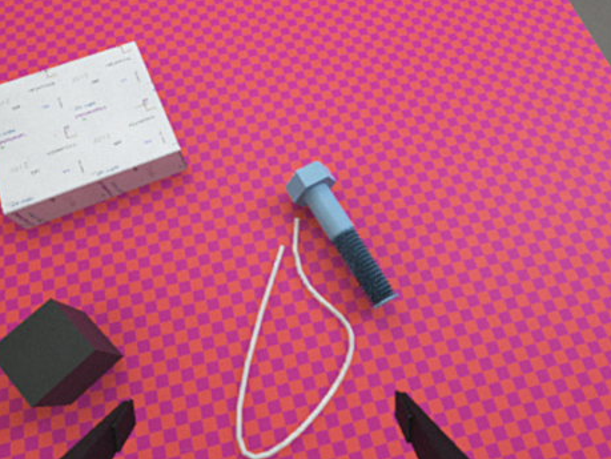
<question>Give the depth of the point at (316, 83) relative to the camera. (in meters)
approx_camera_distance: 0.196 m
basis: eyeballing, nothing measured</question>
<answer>0.357 m.</answer>
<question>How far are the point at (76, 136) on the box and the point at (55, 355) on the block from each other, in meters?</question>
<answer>0.161 m.</answer>
